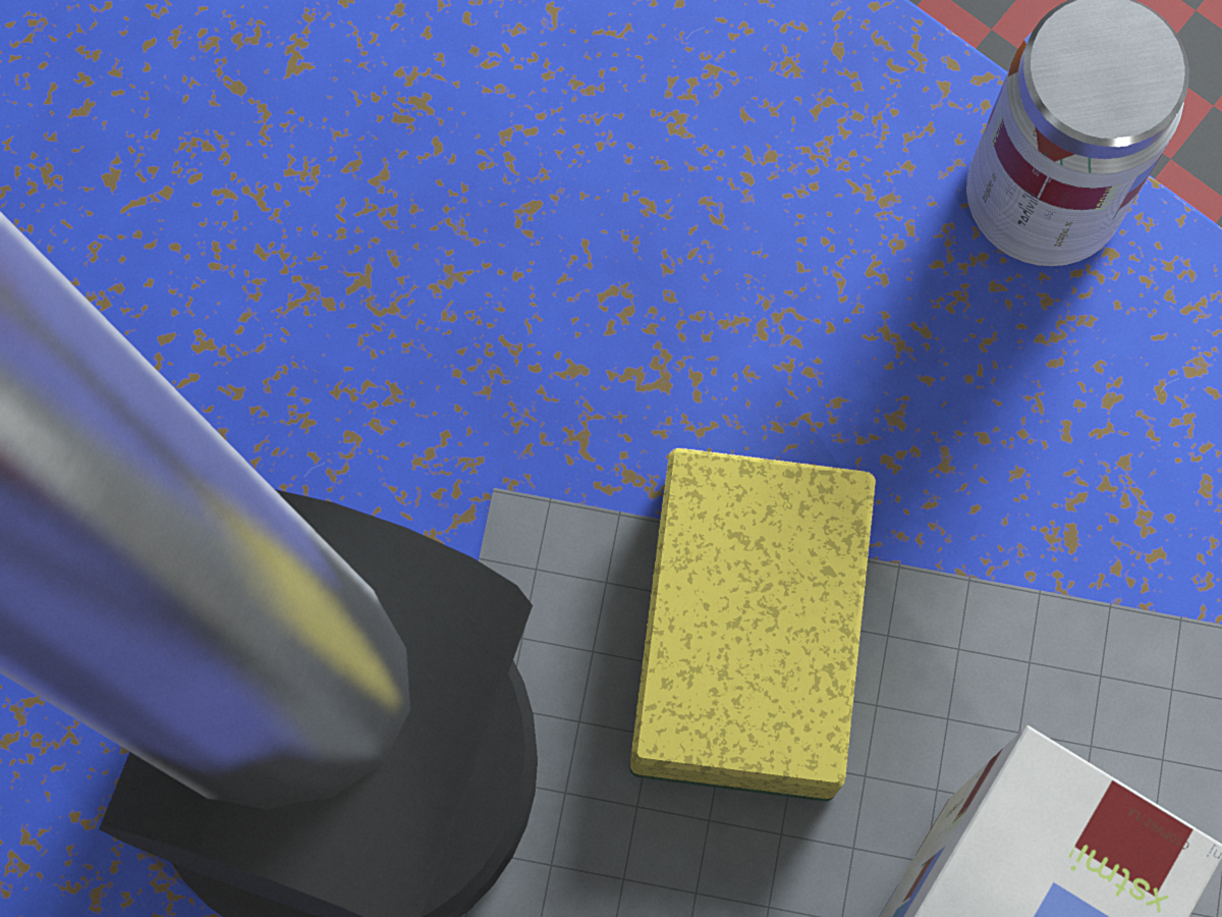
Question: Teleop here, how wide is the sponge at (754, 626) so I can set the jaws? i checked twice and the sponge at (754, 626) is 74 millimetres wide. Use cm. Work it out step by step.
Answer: Real size ≈ 7.4 cm (given)
There's nothing to calculate: the width is 7.4 cm.
